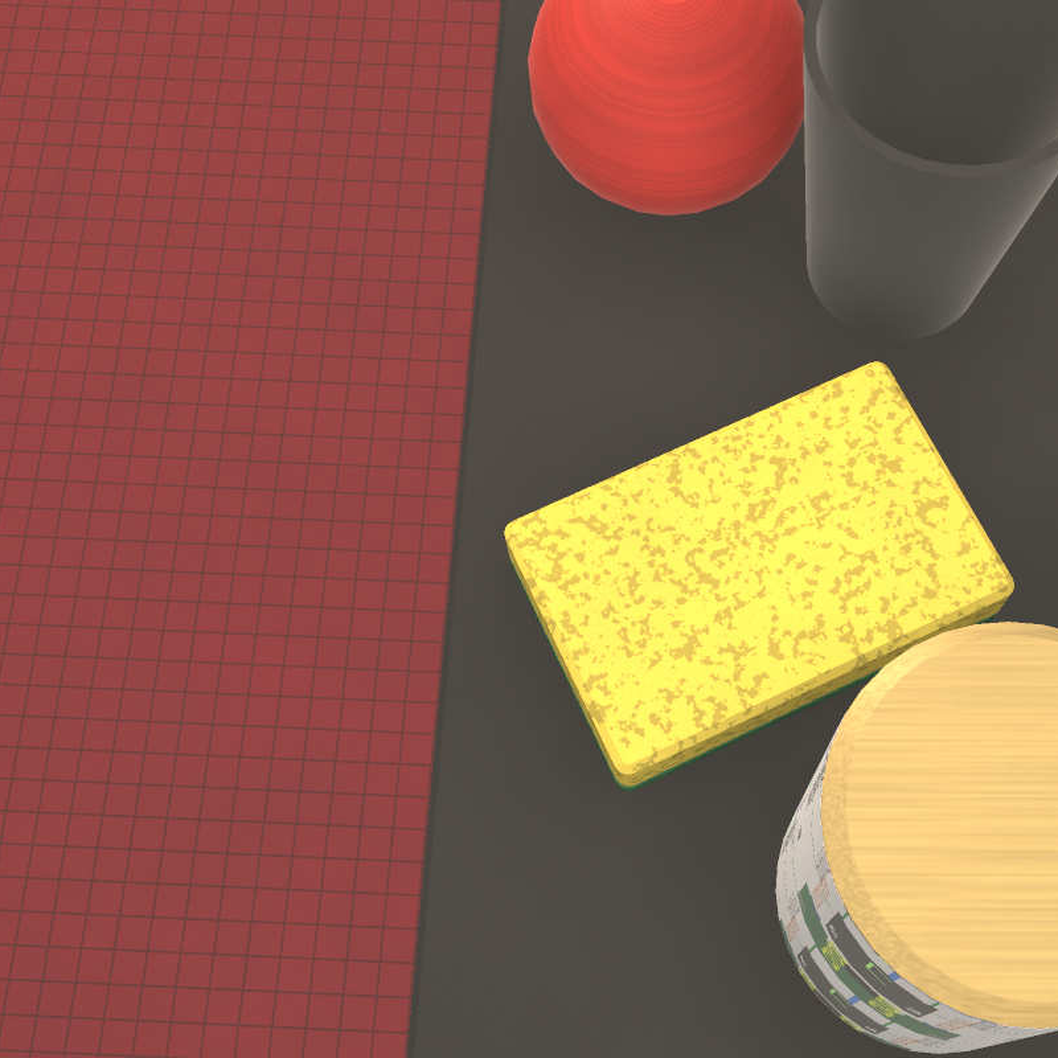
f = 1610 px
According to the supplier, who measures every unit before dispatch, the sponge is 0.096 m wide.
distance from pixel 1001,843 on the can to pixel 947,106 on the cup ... 0.288 m
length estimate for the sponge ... 0.145 m
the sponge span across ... 0.096 m
